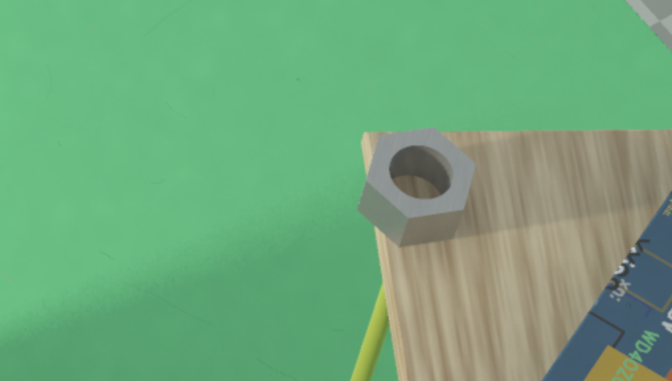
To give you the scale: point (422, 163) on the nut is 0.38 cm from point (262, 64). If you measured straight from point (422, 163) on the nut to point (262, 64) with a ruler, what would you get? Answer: That 0.38 cm doesn't fit this picture. I'd estimate 0.38 m.
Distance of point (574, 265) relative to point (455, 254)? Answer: roughly 0.039 m
